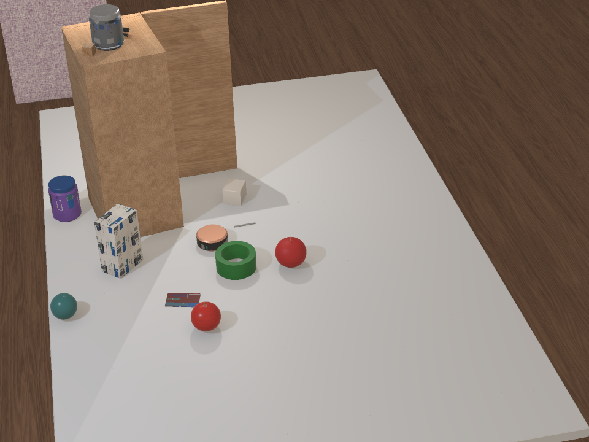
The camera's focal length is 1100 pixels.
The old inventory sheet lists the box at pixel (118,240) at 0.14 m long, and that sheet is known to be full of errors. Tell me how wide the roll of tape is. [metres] 0.11
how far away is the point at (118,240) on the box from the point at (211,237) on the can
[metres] 0.27
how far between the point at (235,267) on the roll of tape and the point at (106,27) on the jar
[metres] 0.69
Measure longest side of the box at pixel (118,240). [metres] 0.18
